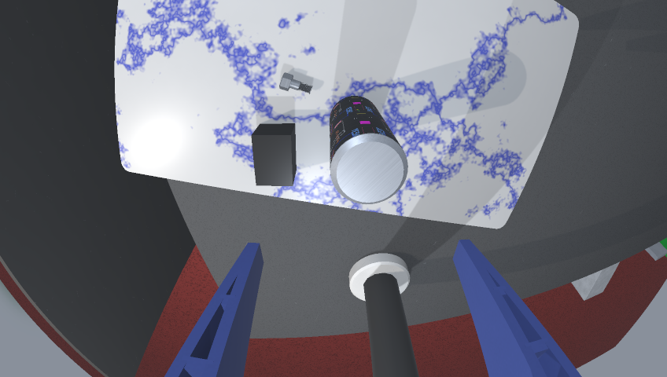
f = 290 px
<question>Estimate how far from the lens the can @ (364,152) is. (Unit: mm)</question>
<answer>roughly 184 mm</answer>
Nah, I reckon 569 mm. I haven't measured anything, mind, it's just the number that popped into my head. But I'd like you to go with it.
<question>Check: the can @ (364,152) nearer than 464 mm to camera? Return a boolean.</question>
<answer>true</answer>
